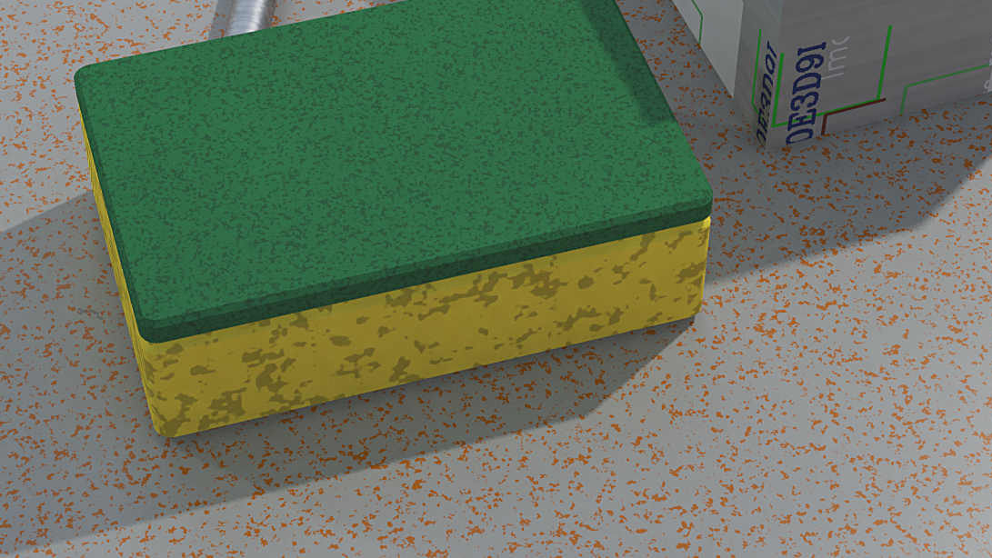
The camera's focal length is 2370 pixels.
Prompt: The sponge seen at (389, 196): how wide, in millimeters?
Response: 74

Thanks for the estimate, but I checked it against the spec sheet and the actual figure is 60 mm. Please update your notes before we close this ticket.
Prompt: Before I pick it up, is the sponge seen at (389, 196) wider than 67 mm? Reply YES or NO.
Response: NO

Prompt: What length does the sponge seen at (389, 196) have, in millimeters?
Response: 86

